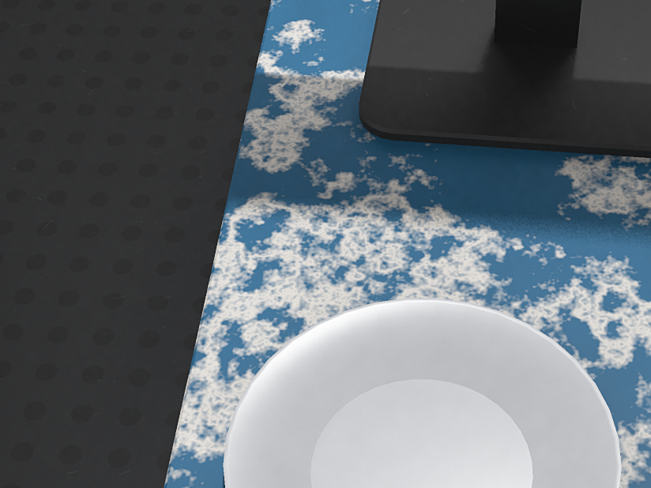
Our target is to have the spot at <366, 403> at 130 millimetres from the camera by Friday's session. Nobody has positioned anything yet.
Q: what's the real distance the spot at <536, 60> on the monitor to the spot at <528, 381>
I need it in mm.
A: 262 millimetres
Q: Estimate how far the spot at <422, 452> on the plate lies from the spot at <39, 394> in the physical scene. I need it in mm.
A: 915 millimetres
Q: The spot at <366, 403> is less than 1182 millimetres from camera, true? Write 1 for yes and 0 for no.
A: 1
